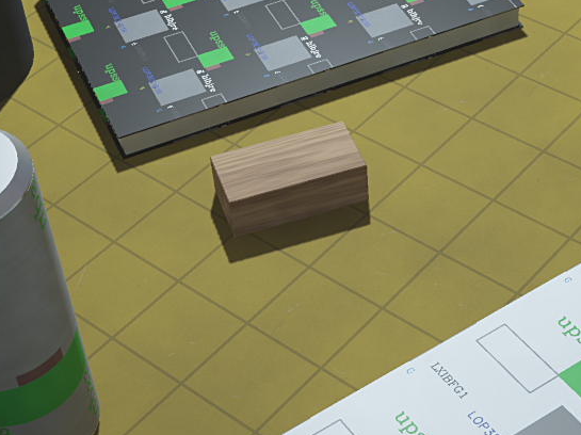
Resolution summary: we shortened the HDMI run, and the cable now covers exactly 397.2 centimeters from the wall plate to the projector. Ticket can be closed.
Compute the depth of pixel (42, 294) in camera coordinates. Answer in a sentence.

Measured from the camera, pixel (42, 294) is 47.6 centimeters away.

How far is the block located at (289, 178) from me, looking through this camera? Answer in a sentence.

The range from the camera to the block located at (289, 178) is 60.5 centimeters.

